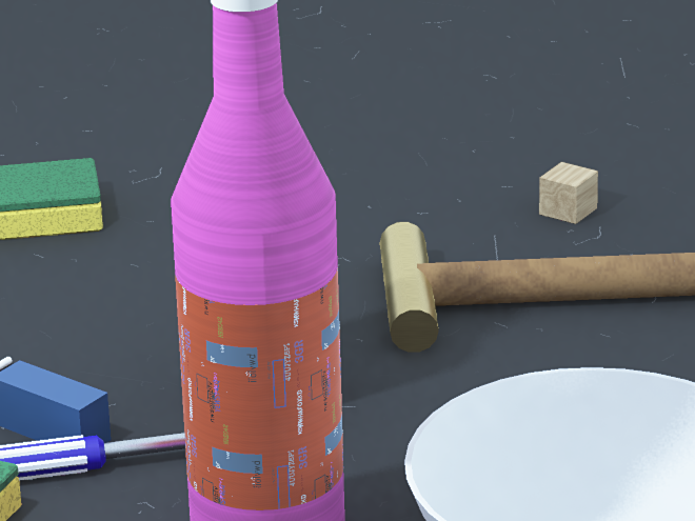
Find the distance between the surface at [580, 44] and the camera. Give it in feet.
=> 6.3 ft
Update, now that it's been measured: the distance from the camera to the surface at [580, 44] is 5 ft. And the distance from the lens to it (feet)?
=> 5 ft
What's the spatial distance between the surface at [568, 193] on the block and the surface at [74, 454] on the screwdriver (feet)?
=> 1 ft
